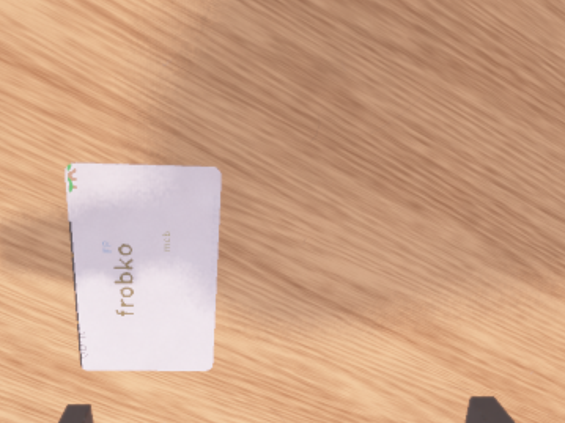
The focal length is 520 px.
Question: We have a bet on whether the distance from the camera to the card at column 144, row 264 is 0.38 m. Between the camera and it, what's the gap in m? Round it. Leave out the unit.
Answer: 0.19

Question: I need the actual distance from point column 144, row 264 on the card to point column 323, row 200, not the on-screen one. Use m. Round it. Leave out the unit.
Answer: 0.07

